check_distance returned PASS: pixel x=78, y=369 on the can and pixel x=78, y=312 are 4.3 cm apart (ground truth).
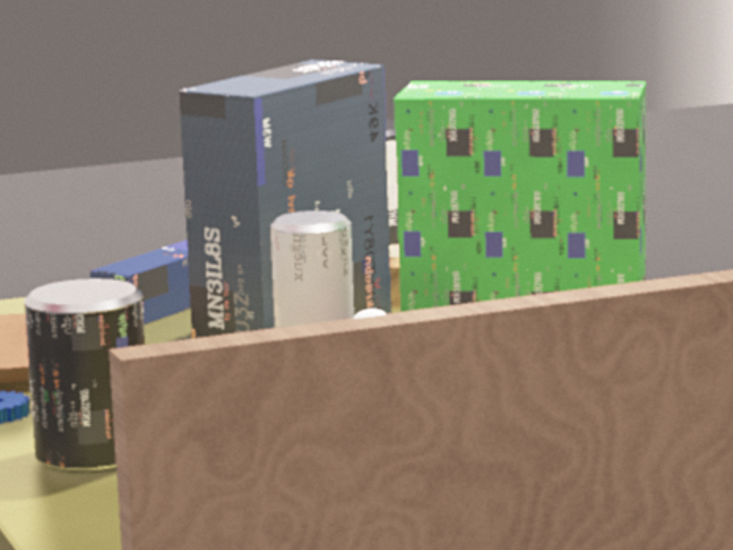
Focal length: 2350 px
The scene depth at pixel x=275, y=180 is 197.7 cm.
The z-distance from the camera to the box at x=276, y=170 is 197.7 cm.
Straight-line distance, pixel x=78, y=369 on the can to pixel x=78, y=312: 4.3 cm.
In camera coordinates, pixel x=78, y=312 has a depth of 171.7 cm.
